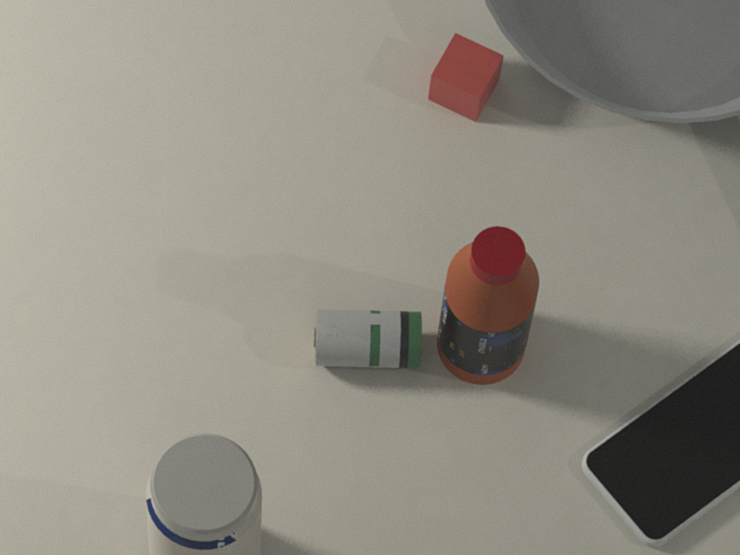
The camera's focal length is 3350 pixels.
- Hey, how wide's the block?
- approximately 0.04 m
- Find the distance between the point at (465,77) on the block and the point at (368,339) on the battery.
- approximately 0.18 m
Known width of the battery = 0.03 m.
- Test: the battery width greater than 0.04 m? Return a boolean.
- false
